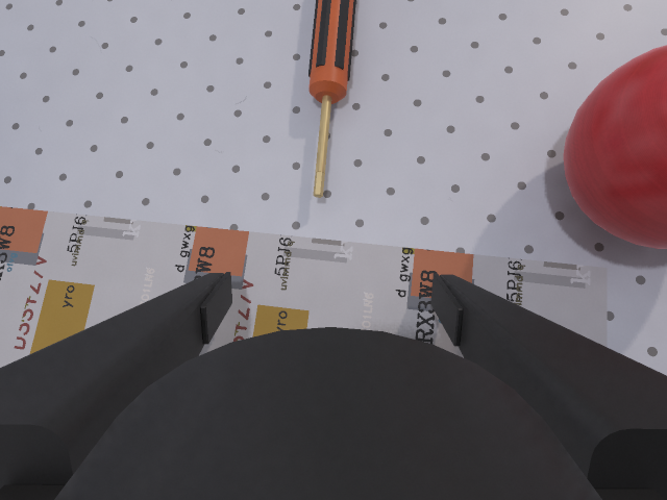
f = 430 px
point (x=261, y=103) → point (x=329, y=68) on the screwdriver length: 3.7 centimeters
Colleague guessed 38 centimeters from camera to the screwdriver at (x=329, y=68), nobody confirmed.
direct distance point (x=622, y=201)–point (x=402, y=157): 8.3 centimeters
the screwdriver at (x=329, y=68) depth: 17.8 centimeters
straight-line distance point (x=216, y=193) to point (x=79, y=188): 6.4 centimeters
